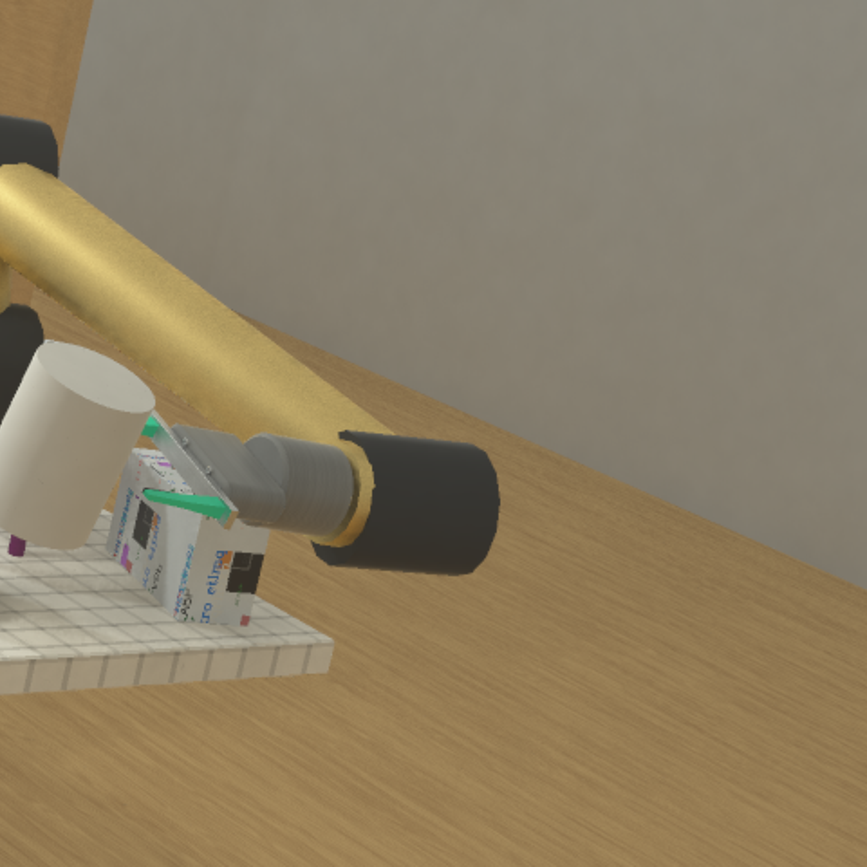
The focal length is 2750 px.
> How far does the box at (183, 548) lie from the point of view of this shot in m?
Maybe 2.16 meters.
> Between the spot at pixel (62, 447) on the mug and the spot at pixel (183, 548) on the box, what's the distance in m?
approx 0.47 meters
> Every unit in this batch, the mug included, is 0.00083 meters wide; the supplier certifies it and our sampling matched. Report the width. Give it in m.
I think there's been a mix-up: it looks like 0.08 meters, not 0.00083 meters.
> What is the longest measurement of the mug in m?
Roughly 0.13 meters at its longest.
